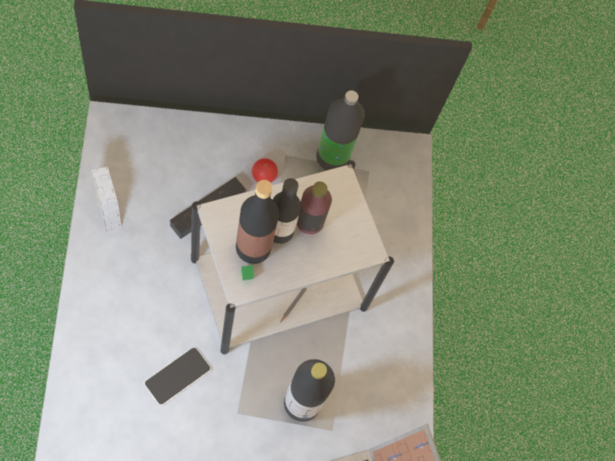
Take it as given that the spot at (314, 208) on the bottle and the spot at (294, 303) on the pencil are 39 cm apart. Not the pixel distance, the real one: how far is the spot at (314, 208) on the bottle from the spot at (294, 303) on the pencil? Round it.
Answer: The straight-line distance between the spot at (314, 208) on the bottle and the spot at (294, 303) on the pencil is 39 cm.
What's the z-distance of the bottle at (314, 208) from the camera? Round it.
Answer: The camera is separated from the bottle at (314, 208) by 177 cm.
